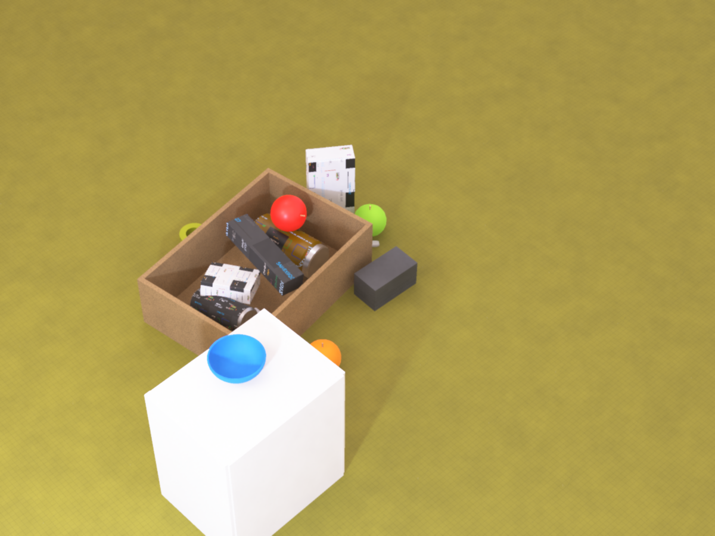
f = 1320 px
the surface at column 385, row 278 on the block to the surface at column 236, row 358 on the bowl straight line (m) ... 0.51
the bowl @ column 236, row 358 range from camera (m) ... 2.1
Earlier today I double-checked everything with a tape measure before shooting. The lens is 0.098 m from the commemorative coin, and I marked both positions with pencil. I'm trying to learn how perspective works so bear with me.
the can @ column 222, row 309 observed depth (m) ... 2.43
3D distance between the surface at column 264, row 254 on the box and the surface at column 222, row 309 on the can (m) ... 0.14
